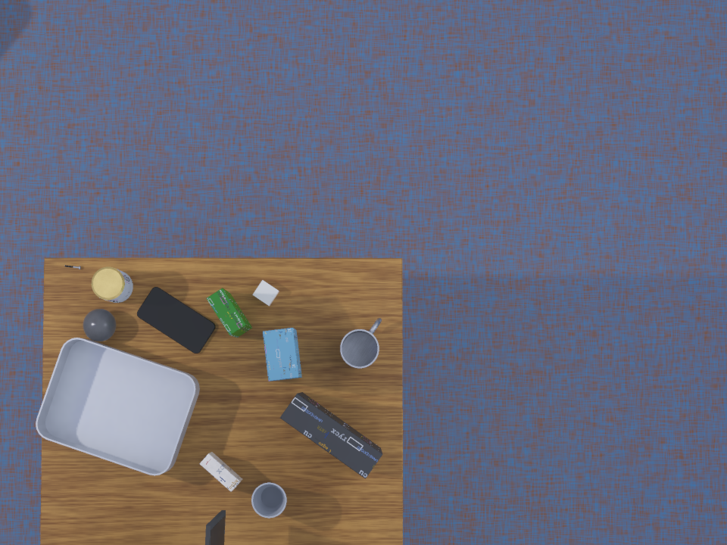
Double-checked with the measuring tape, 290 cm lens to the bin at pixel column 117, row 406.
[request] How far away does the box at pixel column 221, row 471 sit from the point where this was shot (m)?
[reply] 2.83
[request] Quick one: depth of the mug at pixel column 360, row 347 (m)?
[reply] 2.91
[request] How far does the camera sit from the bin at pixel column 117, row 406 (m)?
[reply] 2.9
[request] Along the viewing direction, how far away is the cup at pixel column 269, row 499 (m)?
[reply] 2.89
